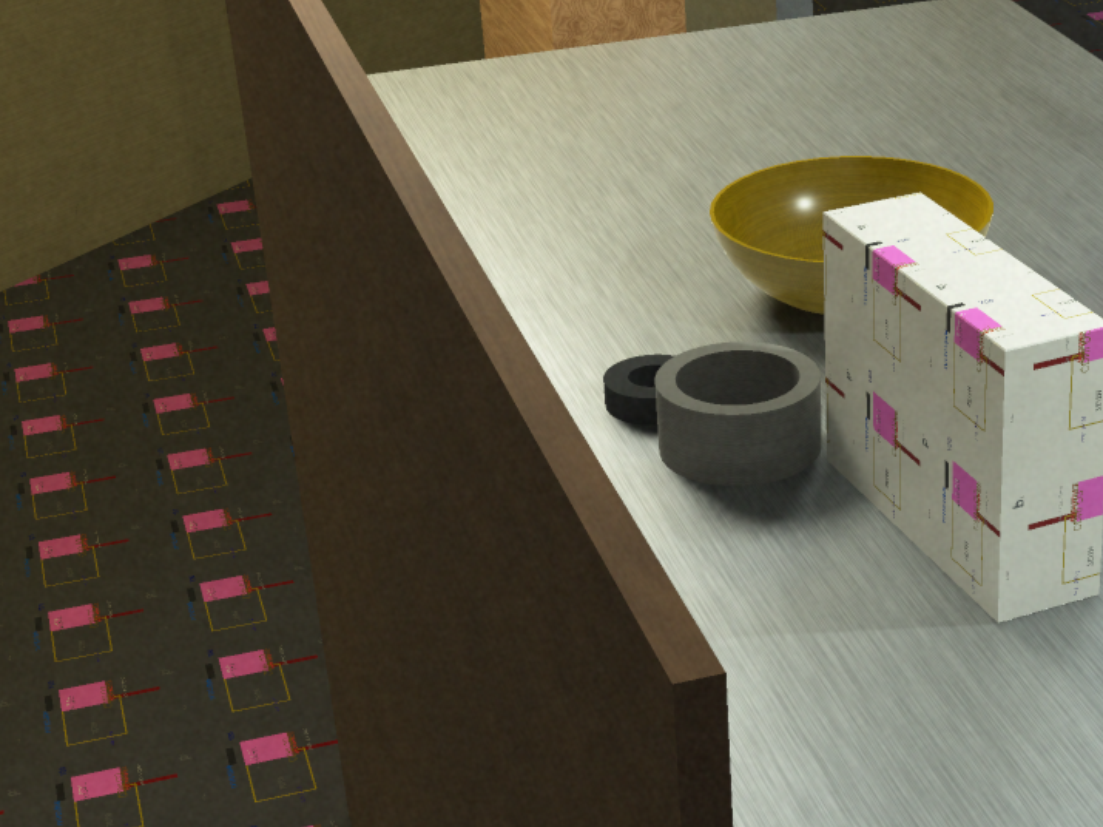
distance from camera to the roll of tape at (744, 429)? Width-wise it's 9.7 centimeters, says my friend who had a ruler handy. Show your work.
Physical size ≈ 9.7 cm (from the question)
Opposite edges: (658, 415), (820, 411)
Apparent size = √((820 − 658)² + (415 − 411)²) = 162 px
Focal length ≈ 2280 px
Depth = focal length × physical size ÷ apparent size = 2280 × 9.7 ÷ 162 = 136.5 cm
